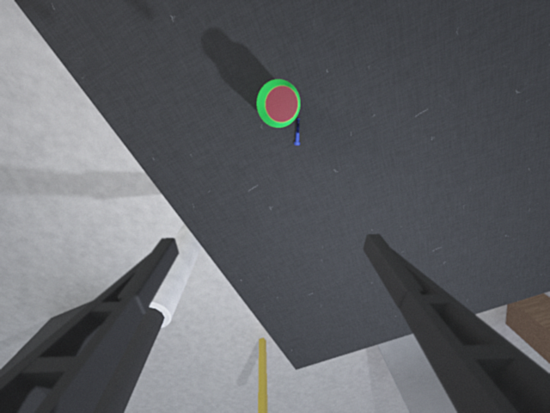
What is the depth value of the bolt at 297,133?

0.322 meters

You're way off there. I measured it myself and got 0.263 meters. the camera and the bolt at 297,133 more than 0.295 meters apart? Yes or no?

no

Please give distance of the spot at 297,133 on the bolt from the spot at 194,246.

0.403 meters

